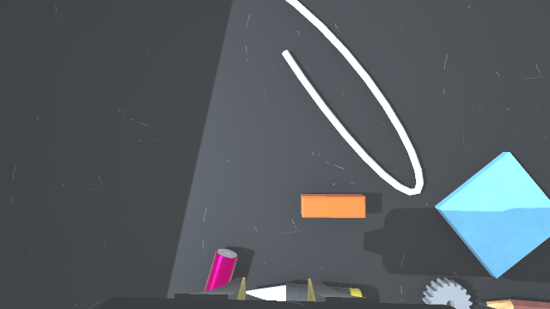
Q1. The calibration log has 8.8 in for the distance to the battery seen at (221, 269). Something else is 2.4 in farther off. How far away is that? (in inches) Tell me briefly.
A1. That would be 11.2 in.

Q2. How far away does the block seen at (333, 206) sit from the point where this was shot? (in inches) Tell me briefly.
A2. The camera is 8.8 in from the block seen at (333, 206).

